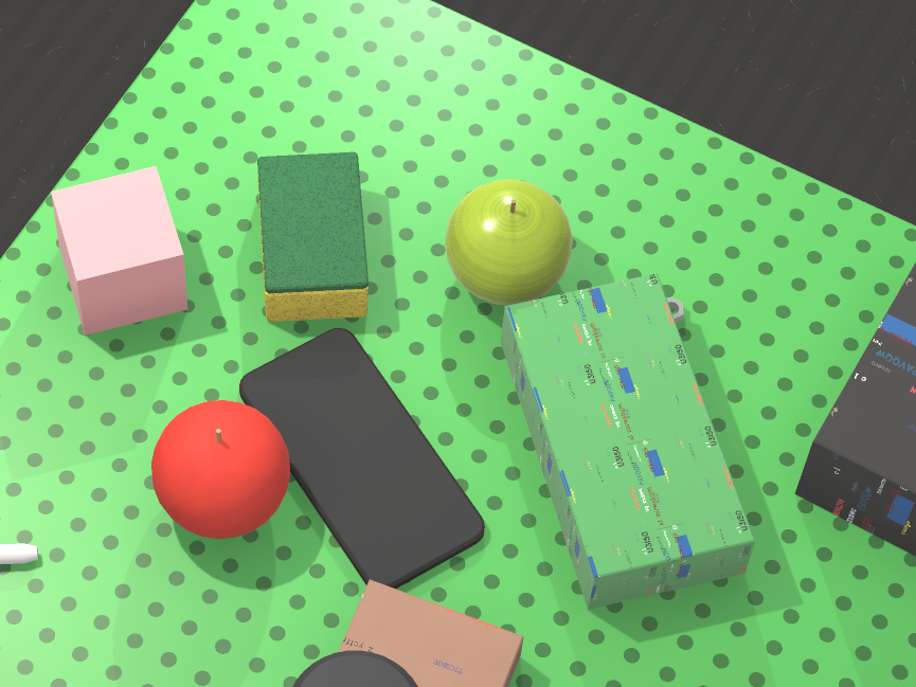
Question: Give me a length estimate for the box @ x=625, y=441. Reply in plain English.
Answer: I make the box @ x=625, y=441 about 0.17 m.

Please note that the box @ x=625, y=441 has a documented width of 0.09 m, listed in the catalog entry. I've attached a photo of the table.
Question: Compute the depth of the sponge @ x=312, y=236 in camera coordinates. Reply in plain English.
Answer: Depth: 1.46 m.

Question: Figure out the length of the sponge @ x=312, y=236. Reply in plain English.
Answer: 0.09 m end to end.

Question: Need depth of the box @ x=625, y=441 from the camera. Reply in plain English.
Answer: The camera is 1.39 m from the box @ x=625, y=441.

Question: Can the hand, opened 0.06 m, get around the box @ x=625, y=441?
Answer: no

